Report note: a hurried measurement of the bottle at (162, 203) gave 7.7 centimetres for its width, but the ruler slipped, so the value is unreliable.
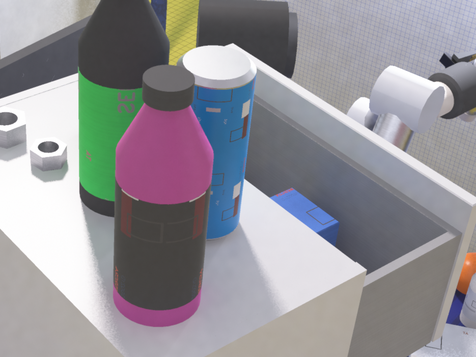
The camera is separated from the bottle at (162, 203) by 59.7 centimetres.
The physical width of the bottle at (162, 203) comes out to 5.7 centimetres.
